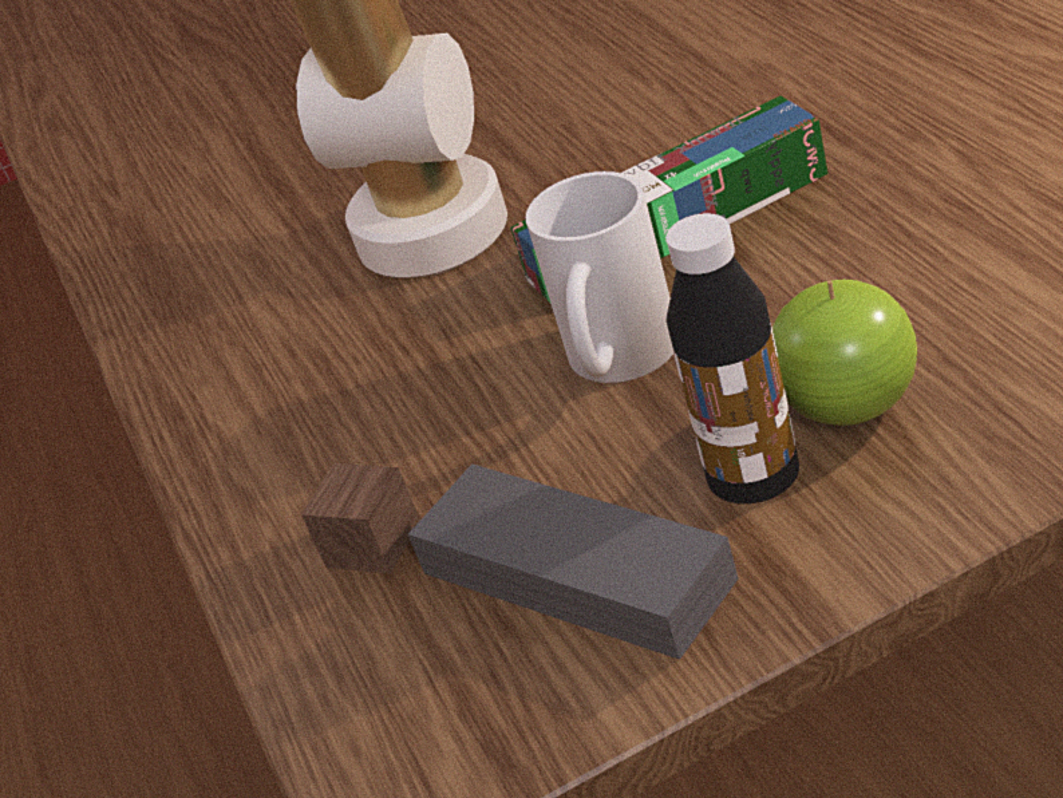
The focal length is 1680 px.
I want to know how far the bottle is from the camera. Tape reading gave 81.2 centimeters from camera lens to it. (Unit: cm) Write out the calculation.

Distance from the camera = 81.2 cm, as given
There's nothing to calculate: the depth is 81.2 cm.
